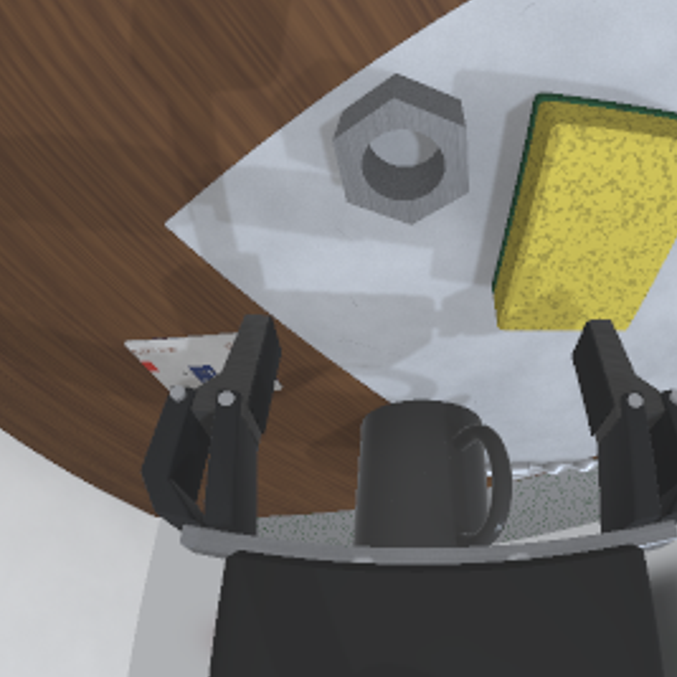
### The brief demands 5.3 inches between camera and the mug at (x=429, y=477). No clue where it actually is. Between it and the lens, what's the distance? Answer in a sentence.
The distance from the camera to the mug at (x=429, y=477) is 9.5 inches.

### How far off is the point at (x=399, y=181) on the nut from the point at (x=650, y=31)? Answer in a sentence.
The Euclidean distance from the point at (x=399, y=181) on the nut to the point at (x=650, y=31) measures 3.8 inches.

